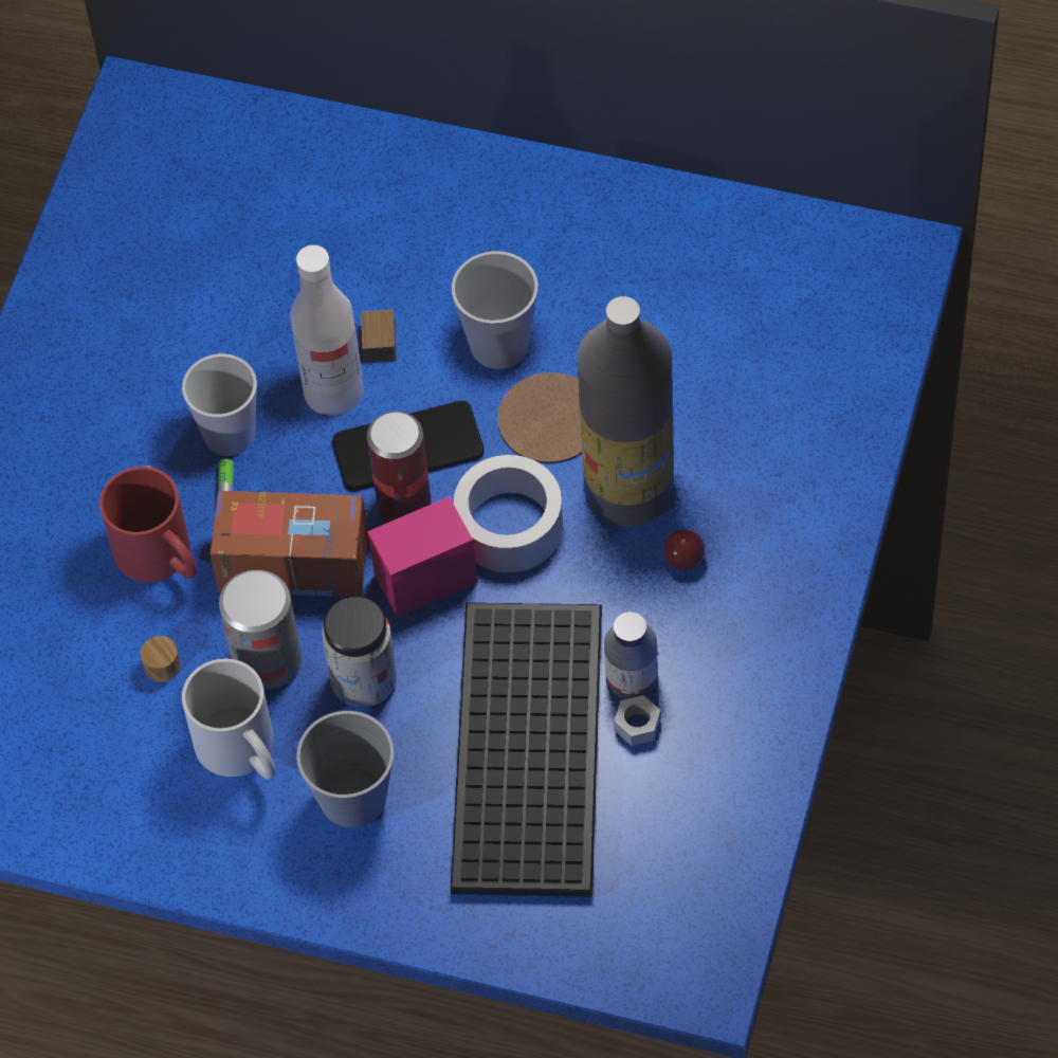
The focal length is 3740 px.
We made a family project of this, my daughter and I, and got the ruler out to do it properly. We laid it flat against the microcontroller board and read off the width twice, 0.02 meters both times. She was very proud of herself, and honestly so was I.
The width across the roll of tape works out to 0.1 meters.
